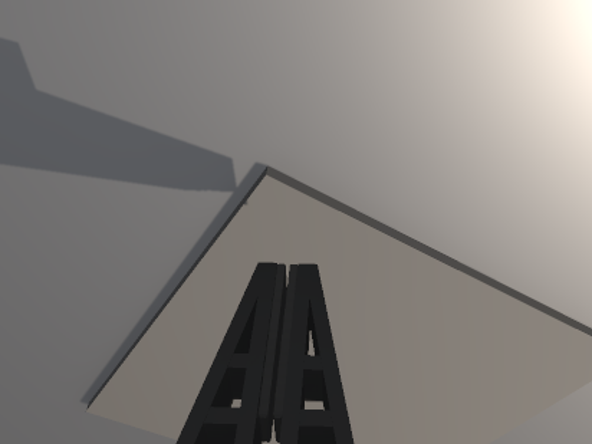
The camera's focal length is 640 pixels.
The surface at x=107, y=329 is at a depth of 7 in.
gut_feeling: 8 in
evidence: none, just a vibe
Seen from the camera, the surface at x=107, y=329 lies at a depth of 7 in.
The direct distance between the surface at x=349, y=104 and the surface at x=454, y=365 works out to 3 in.
